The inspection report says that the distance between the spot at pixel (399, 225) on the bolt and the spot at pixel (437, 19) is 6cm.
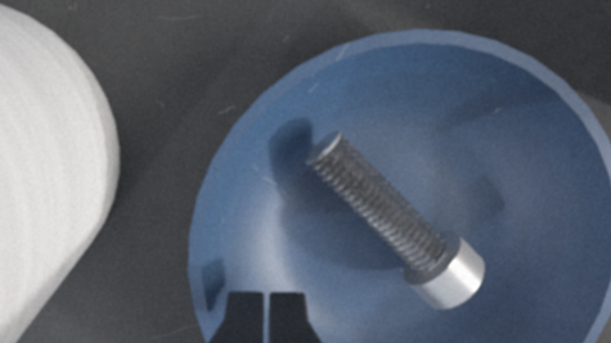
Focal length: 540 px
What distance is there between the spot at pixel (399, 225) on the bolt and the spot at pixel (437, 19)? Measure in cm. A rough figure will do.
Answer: 6
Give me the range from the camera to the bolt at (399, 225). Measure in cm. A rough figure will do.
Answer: 14
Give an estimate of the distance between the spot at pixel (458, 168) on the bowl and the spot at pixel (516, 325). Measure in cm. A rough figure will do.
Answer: 5
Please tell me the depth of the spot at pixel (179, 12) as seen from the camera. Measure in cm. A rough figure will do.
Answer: 14
